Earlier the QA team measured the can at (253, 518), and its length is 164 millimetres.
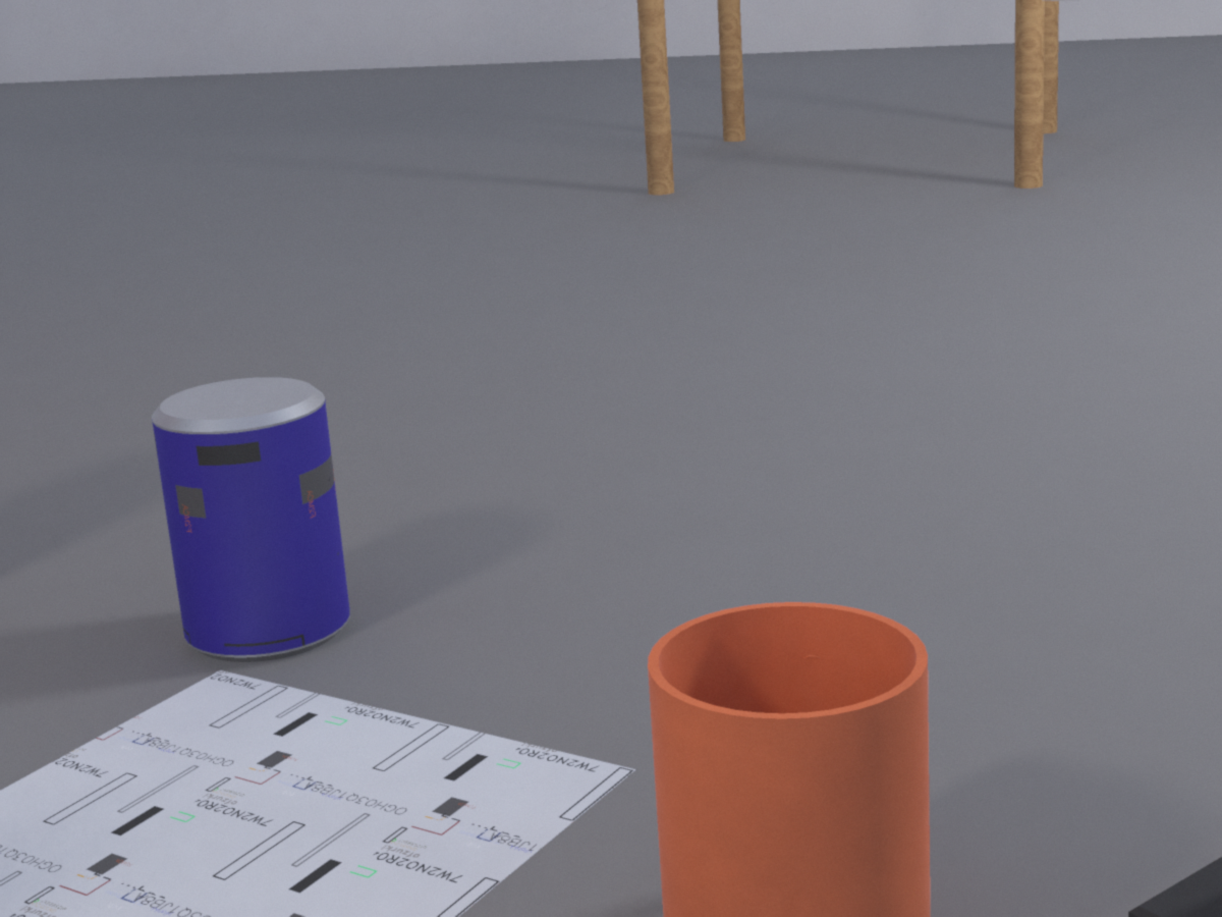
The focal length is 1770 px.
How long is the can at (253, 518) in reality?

164 millimetres

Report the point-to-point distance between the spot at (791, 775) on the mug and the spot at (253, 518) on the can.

462 millimetres

